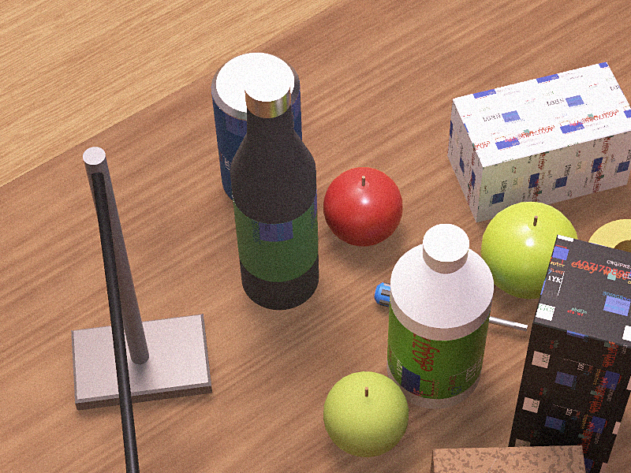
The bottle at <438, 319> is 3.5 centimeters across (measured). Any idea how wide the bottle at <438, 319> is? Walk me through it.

True span: about 3.5 cm (your figure)
There's nothing to calculate: the width is 3.5 cm.
